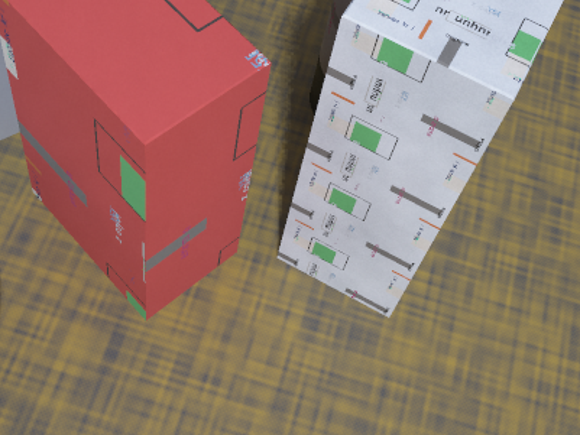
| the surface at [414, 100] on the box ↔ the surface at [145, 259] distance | 0.15 metres |
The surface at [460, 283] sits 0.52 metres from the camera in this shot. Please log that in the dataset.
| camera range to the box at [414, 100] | 0.36 metres |
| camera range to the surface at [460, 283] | 0.52 metres |
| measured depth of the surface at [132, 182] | 0.37 metres |
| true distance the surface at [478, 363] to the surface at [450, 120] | 0.19 metres |
